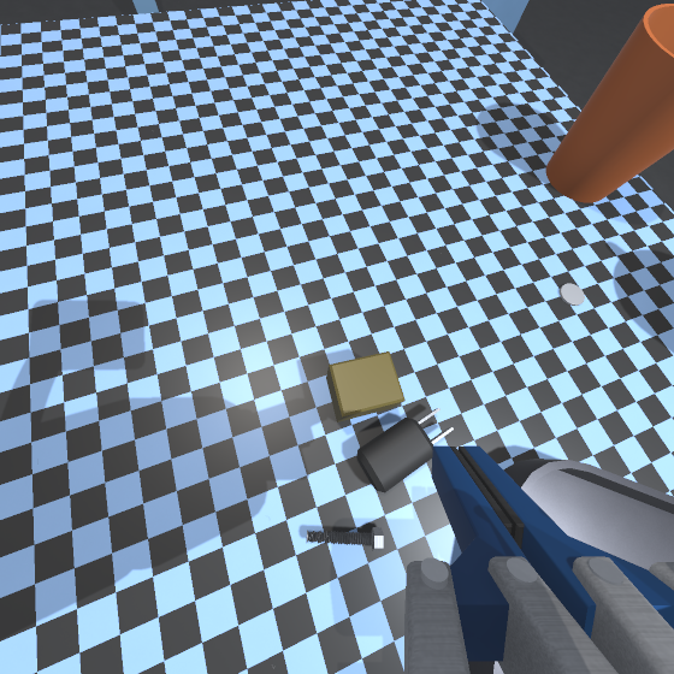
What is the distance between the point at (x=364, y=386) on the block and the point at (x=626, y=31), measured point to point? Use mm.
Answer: 2861
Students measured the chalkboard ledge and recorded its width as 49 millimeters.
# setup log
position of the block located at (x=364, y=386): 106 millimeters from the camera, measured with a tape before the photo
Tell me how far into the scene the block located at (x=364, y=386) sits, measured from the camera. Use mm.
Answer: 106
